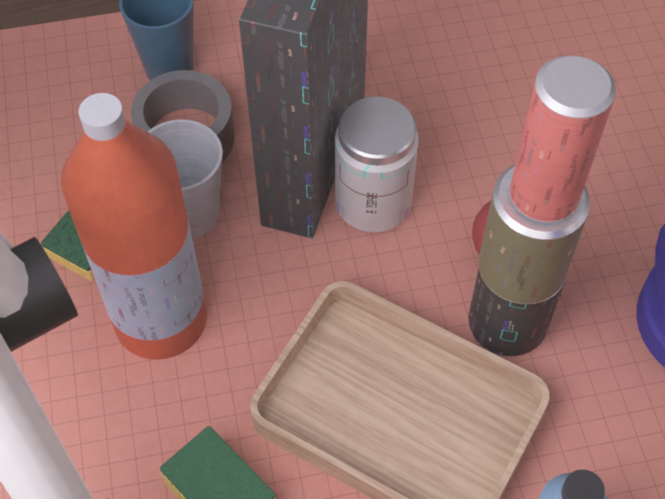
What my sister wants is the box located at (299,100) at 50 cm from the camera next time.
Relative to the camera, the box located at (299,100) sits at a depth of 90.1 cm.
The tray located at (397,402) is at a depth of 98.8 cm.
